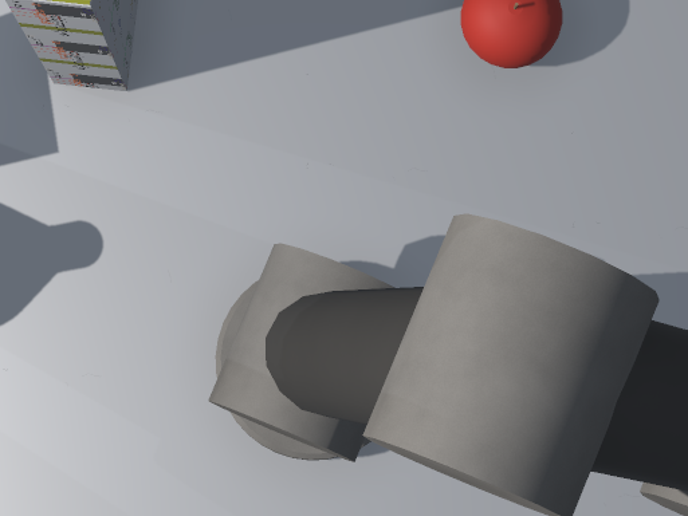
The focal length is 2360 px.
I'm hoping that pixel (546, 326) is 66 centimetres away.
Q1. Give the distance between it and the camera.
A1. About 111.2 centimetres

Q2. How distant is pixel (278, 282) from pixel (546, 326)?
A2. About 50.8 centimetres

